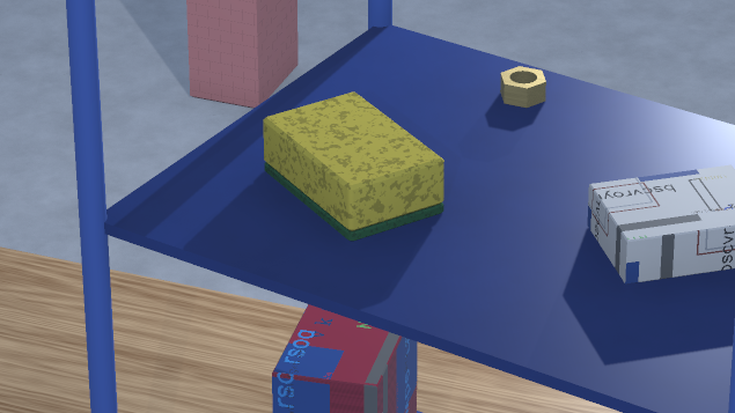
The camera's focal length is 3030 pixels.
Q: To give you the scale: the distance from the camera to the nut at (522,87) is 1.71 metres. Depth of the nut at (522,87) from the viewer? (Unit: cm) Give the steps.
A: Distance from the camera = 171.0 cm (given)
There's nothing to calculate: the depth is 171.0 cm.
